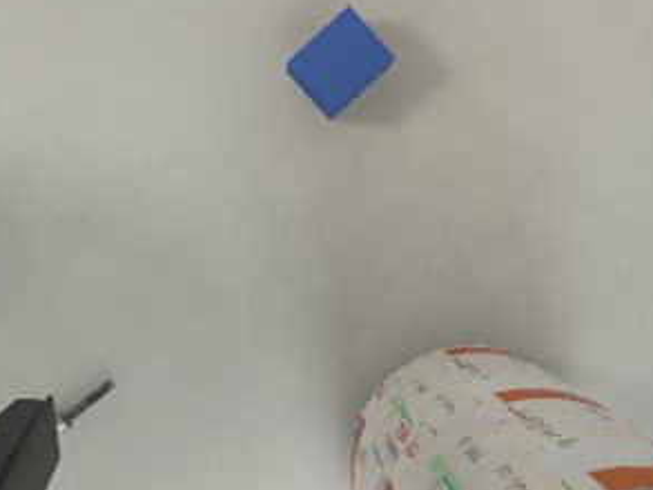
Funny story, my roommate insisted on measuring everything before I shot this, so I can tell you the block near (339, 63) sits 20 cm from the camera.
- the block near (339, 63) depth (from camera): 20 cm
